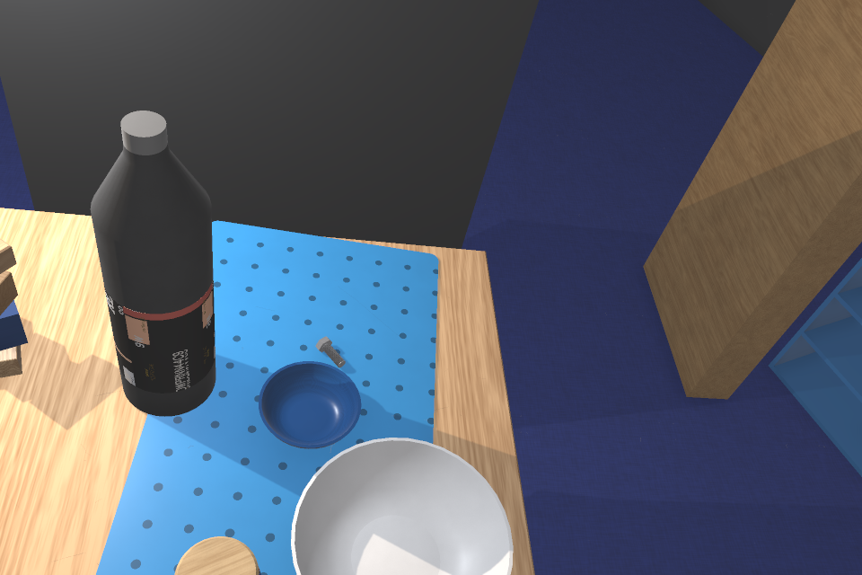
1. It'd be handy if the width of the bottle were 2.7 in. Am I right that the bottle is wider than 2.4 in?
Yep
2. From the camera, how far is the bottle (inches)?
23.1 in
